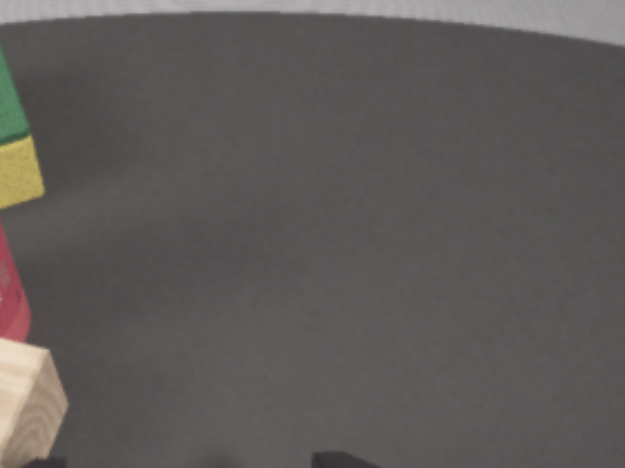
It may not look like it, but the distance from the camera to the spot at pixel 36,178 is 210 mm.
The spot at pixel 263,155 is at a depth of 245 mm.
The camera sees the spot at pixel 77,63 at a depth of 276 mm.
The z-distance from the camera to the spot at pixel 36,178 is 210 mm.
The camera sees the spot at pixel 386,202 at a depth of 237 mm.
